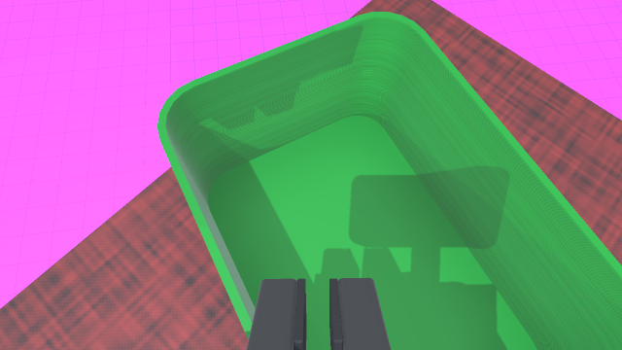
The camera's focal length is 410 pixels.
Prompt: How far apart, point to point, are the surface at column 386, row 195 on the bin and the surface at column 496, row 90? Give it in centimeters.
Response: 11.4 centimeters or so.

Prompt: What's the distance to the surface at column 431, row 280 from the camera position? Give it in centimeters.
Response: The surface at column 431, row 280 sits about 22.3 centimeters away.

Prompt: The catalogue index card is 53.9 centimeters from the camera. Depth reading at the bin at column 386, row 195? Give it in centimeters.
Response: That's 24.3 centimeters.

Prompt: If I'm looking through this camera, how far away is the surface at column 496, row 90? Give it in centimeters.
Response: Depth: 28.1 centimeters.

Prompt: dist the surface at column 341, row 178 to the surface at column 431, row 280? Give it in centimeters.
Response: That's roughly 7.7 centimeters.

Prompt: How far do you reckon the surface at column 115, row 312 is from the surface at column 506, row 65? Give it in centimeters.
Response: That's roughly 29.3 centimeters.

